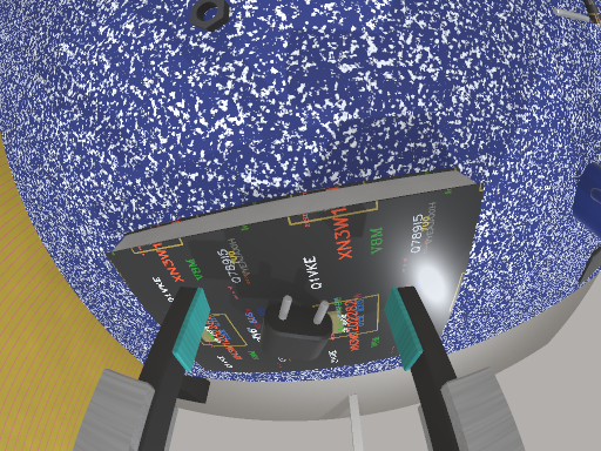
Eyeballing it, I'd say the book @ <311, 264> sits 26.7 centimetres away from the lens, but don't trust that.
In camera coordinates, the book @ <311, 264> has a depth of 11.4 centimetres.
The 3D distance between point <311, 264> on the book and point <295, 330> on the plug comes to 3.6 centimetres.
